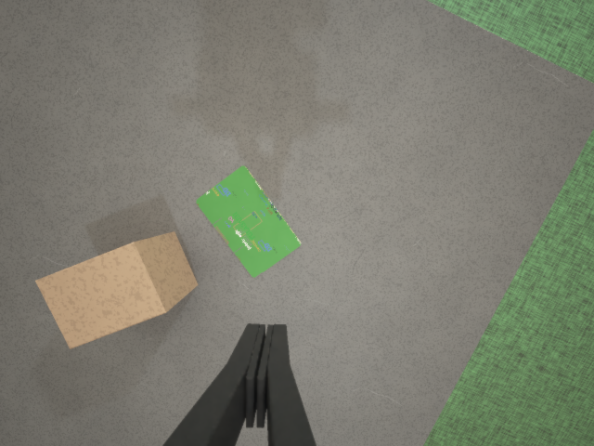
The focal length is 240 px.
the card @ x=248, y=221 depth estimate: 20.8 centimetres
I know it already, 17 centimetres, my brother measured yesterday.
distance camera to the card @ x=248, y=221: 17 centimetres
